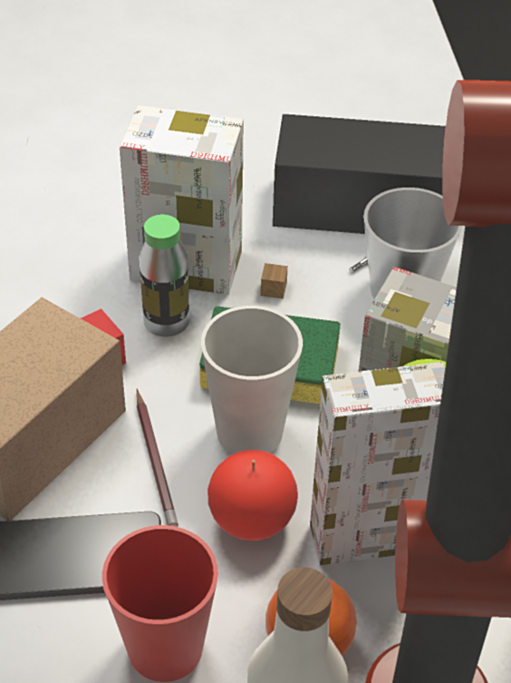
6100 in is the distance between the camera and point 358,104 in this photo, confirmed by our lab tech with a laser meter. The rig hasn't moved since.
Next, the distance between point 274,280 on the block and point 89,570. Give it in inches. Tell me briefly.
13.3 in
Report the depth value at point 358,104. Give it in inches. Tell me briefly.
That 6100 in doesn't fit this picture. I'd estimate 53.8 in.
